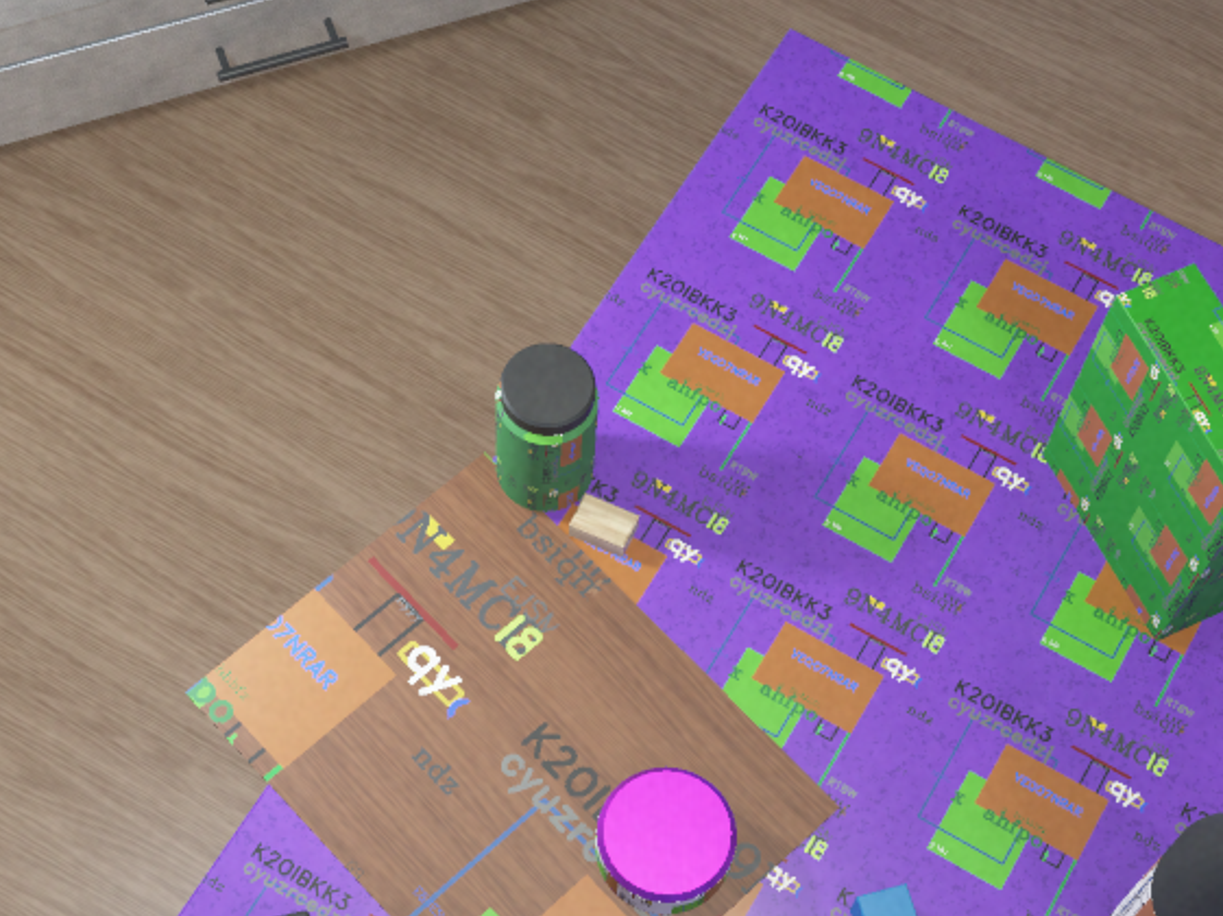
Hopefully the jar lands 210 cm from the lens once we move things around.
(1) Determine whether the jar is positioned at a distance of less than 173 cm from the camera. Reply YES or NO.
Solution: YES
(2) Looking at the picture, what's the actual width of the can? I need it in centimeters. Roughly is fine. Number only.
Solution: 8
